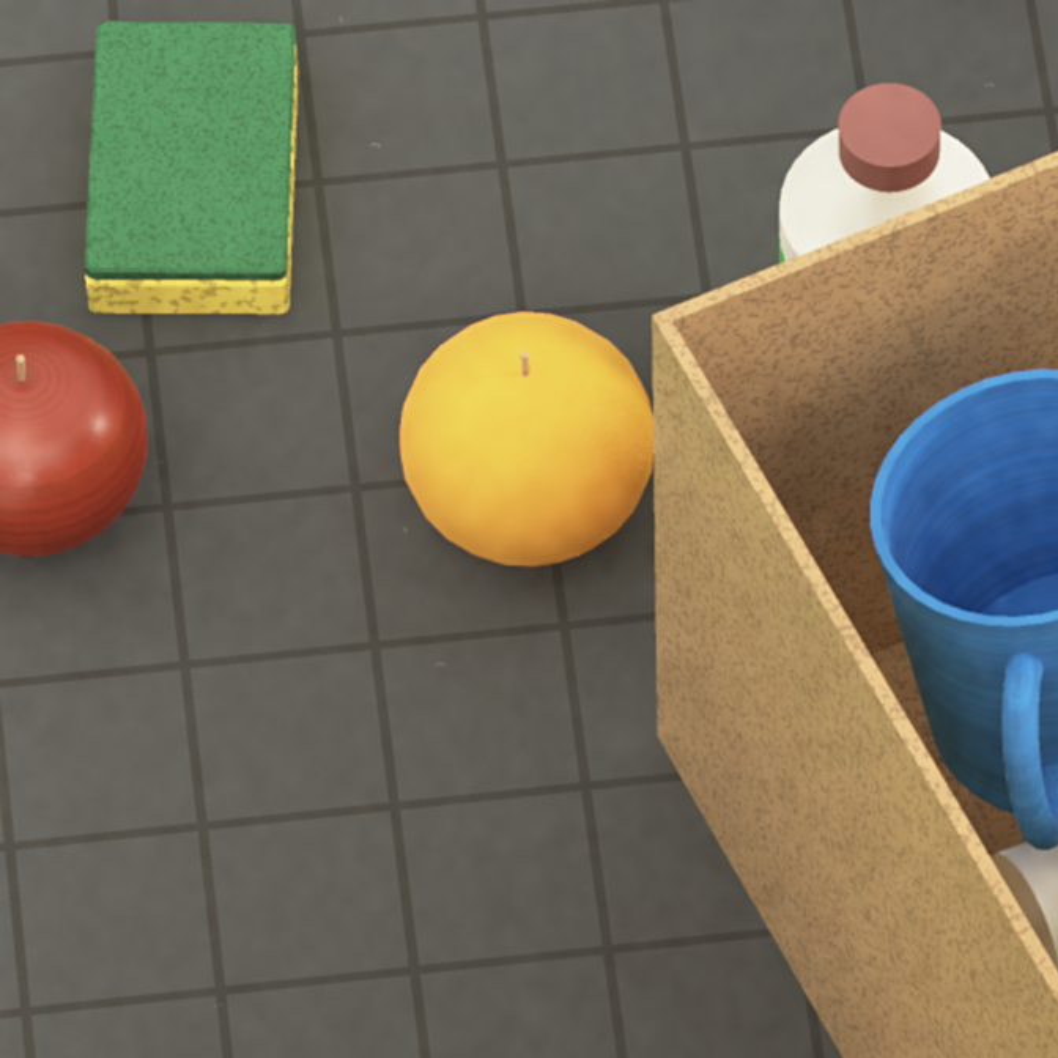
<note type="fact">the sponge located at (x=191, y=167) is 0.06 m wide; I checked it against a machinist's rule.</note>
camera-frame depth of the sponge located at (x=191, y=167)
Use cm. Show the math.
Actual size = 6.0 cm, as given
Opposite edges: (90, 164), (293, 171)
Size in pixels = sqrt((293 - 90)**2 + (171 - 164)**2) = 203 px
Focal length ~ 9820 px
Depth = focal length * actual size / size in pixels = 9820 * 6.0 / 203 = 290.2 cm
